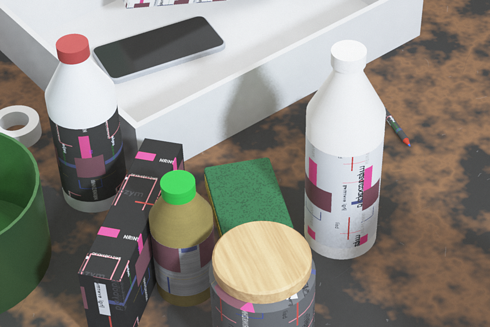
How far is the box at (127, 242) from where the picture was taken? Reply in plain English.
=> The distance between the lens and the box at (127, 242) is 94.6cm.
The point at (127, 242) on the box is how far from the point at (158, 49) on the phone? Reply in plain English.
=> The straight-line distance between the point at (158, 49) on the phone and the point at (127, 242) on the box is 38.6cm.
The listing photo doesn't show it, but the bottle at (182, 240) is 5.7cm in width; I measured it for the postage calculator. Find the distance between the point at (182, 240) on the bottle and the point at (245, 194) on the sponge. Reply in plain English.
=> Taking depth into account, the point at (182, 240) on the bottle and the point at (245, 194) on the sponge are 15cm apart.
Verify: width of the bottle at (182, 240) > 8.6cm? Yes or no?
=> No.
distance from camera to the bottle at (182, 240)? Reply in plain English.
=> Relative to the camera, the bottle at (182, 240) sits at a depth of 96.8cm.
